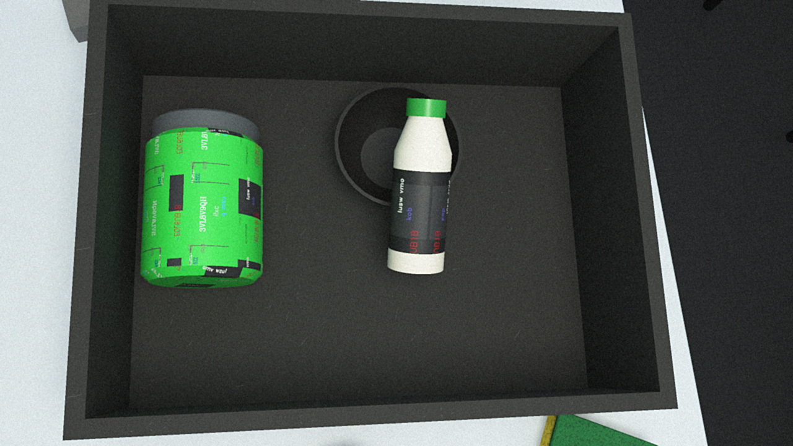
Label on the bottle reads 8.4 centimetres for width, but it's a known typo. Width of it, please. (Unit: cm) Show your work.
Depth ~ 51.2 cm
Edge pixels: (392, 184), (449, 188)
Size in pixels = sqrt((449 - 392)**2 + (188 - 184)**2) = 57 px
Focal length ~ 680 px
Real size = depth * size in pixels / focal length = 51.2 * 57 / 680 = 4.3 cm
